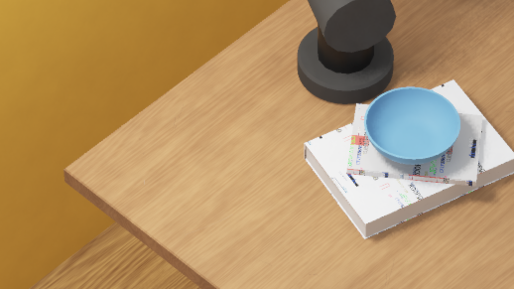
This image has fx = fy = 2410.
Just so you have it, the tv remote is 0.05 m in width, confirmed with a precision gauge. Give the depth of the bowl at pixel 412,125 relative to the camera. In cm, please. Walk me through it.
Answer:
True size ~ 12.6 cm
Edges: (364, 125), (459, 125)
Size in pixels = 459 - 364 = 95 px
Distance = focal length * true size / size in pixels = 2410 * 12.6 / 95 = 319.6 cm
